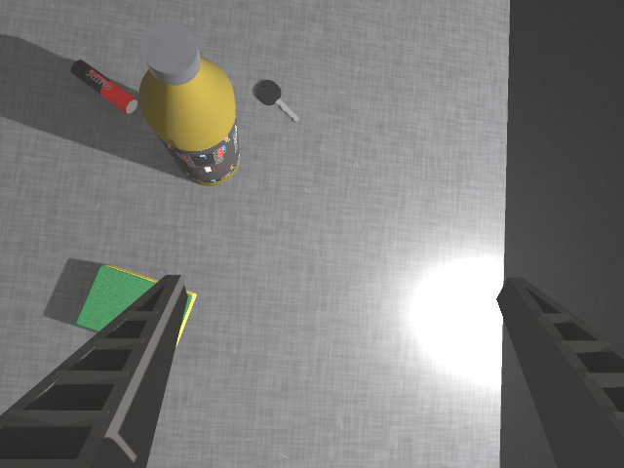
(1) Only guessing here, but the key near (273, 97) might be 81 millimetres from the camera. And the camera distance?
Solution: Around 413 millimetres.
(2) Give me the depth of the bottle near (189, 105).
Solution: Around 236 millimetres.
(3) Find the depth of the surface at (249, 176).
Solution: Looks like 403 millimetres.
